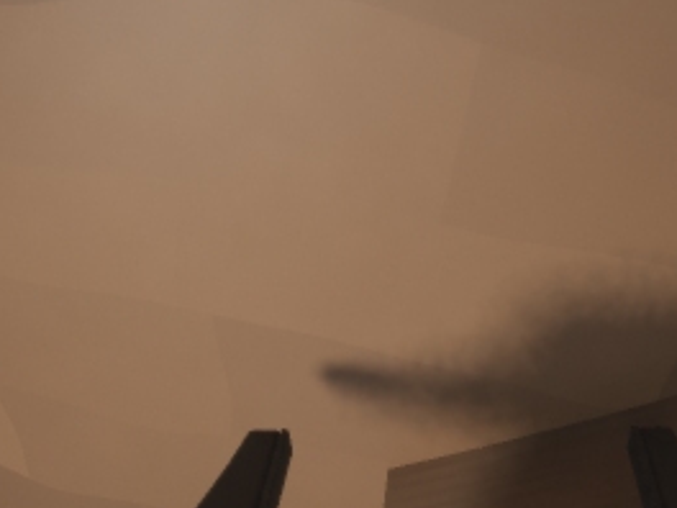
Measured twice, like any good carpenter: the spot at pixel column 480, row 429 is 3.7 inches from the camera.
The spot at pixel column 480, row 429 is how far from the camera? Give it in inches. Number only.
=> 3.7
